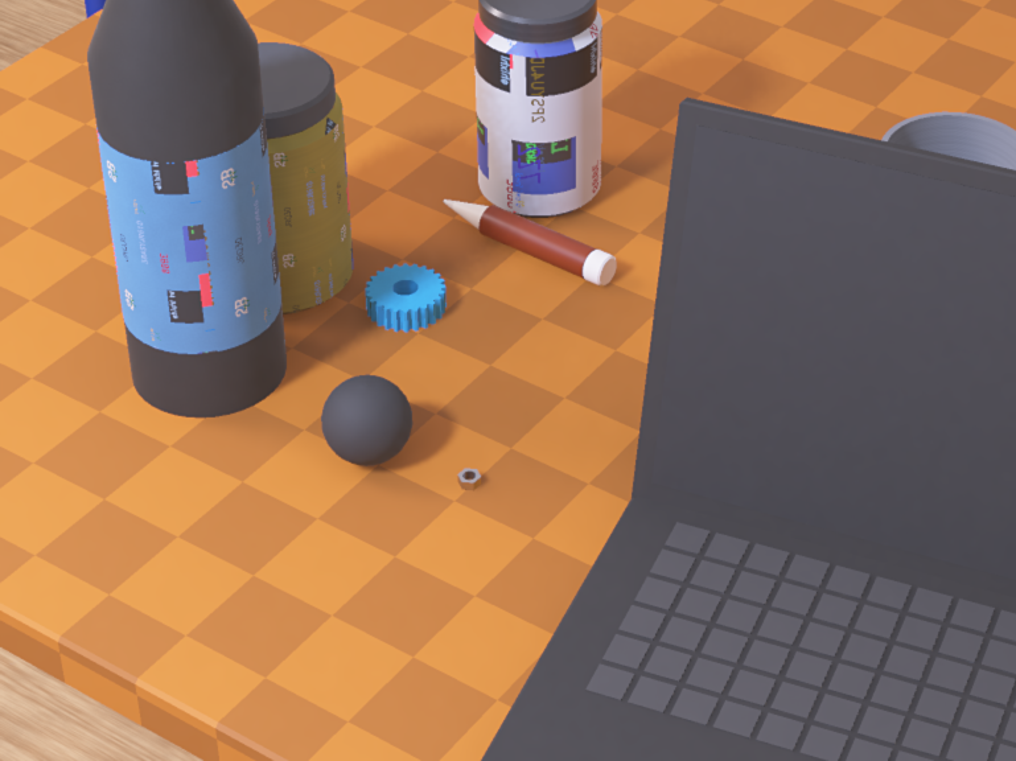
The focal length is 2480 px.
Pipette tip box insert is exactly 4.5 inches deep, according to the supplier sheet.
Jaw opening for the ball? 1.6 inches.
